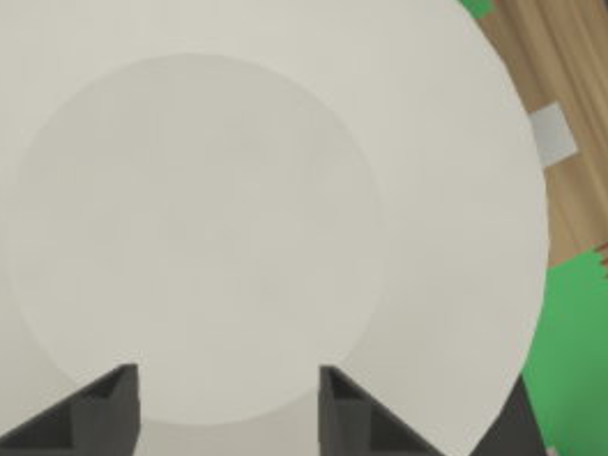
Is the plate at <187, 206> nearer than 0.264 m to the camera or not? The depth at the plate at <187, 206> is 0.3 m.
no
